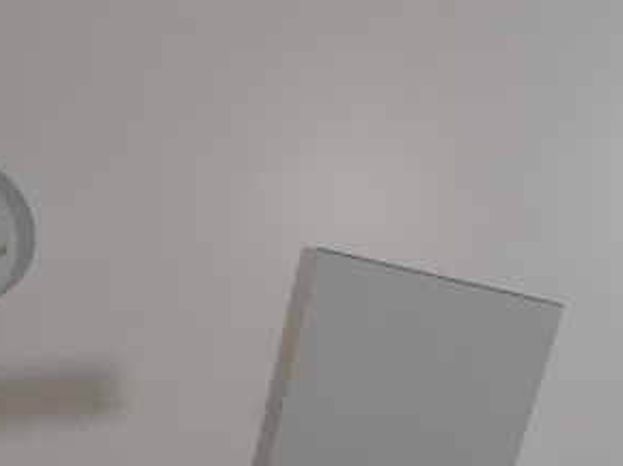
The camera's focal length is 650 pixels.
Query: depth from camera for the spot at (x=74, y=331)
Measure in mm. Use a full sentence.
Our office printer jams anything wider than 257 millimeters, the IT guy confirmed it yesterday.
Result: Seen from the camera, the spot at (x=74, y=331) lies at a depth of 263 millimeters.
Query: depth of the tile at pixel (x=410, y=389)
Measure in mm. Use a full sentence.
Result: The camera is separated from the tile at pixel (x=410, y=389) by 255 millimeters.
